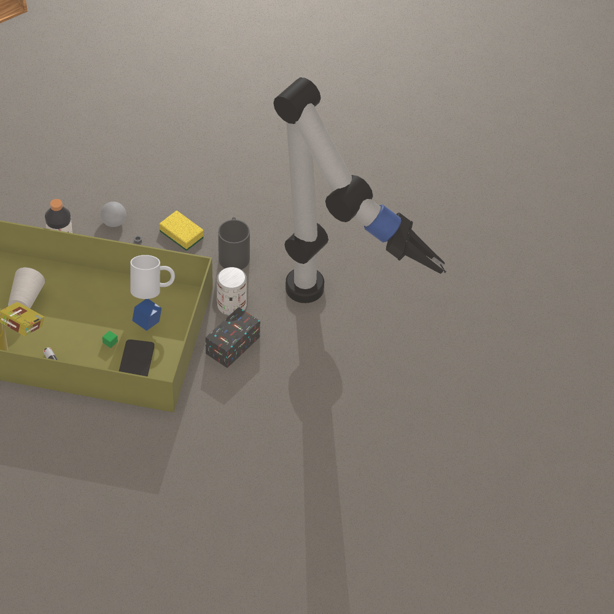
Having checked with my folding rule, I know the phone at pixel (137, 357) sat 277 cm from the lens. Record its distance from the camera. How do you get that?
Distance from the camera ≈ 277.0 cm, as given
No estimate is needed, so the answer is 277.0 cm.
